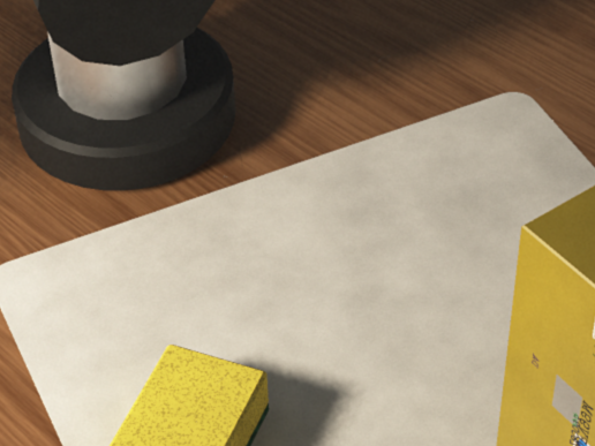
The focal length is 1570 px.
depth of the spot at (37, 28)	1069 mm
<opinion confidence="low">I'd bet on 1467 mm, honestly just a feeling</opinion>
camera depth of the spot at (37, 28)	1069 mm
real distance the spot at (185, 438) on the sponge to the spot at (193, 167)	228 mm
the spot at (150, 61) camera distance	923 mm
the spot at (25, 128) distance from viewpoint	950 mm
